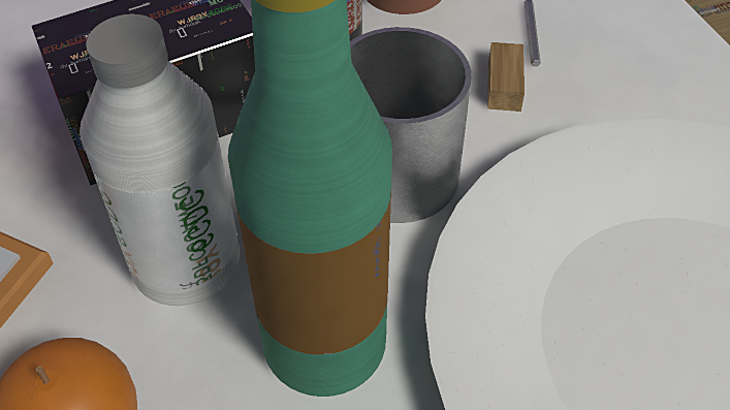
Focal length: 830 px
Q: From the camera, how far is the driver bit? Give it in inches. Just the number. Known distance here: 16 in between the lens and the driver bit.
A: 16
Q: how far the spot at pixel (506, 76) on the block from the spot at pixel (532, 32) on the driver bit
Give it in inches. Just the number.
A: 1.8
